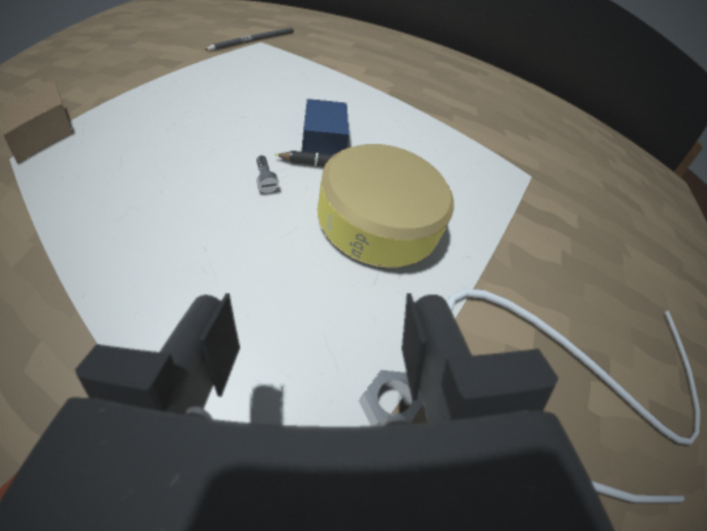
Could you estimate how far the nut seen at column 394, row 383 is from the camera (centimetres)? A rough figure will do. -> Approximately 16 cm.
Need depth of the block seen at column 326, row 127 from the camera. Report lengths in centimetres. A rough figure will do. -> Approximately 25 cm.
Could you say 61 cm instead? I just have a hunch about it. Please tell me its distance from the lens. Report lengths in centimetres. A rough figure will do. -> Approximately 25 cm.
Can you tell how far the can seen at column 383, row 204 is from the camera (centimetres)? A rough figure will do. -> Approximately 19 cm.
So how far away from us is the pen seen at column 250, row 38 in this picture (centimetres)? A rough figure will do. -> Approximately 39 cm.
